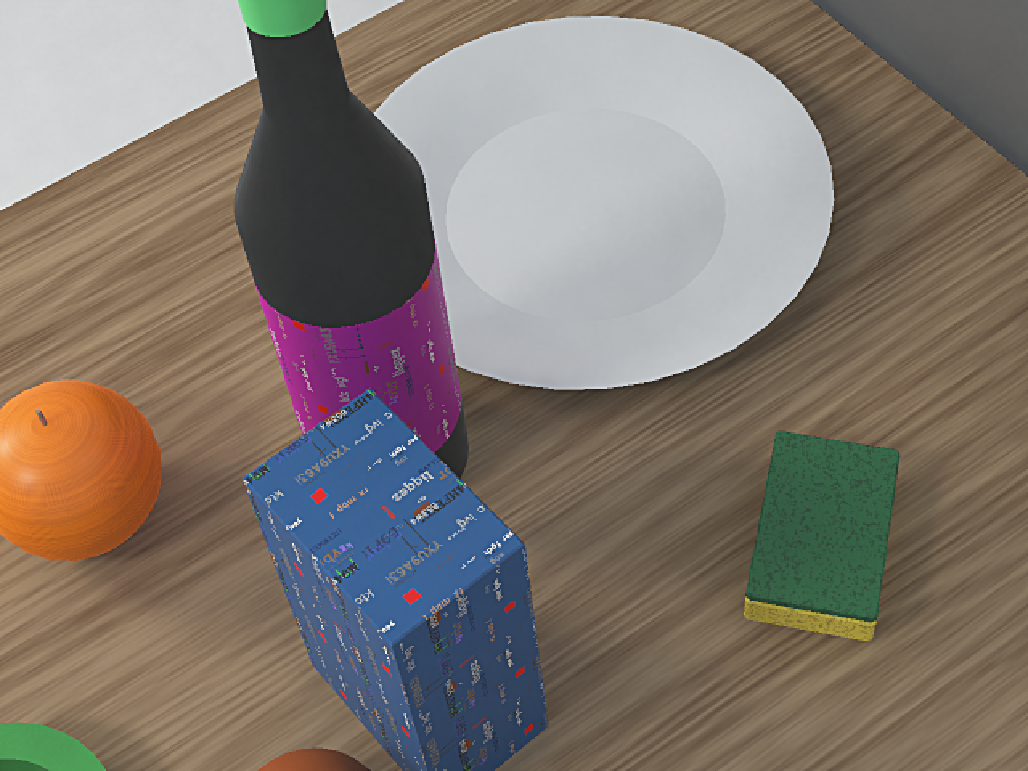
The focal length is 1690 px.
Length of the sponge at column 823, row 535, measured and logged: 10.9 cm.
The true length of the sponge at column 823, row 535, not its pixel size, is 10.9 cm.
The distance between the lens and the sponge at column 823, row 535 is 91.2 cm.
